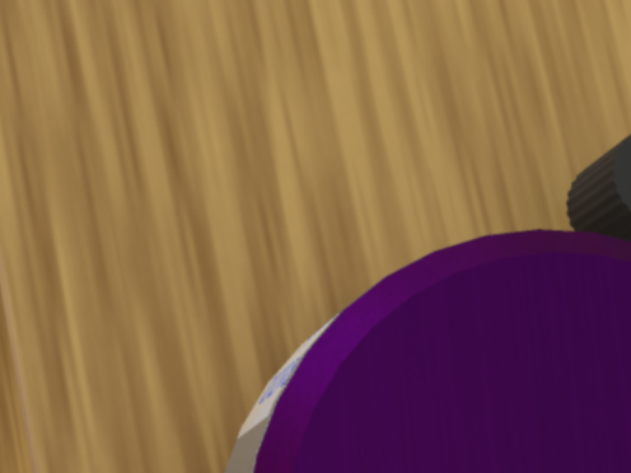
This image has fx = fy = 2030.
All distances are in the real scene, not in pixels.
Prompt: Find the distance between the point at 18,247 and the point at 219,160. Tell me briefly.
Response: Roughly 3 cm in a straight line.

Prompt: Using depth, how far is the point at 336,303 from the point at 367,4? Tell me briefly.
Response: Around 5 cm, point to point.

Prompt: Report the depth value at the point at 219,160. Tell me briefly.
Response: Roughly 30 cm.

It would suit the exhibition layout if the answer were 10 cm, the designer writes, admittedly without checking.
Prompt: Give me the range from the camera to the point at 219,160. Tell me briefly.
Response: About 30 cm.

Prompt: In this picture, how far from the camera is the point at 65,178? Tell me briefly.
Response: Somewhere near 29 cm.

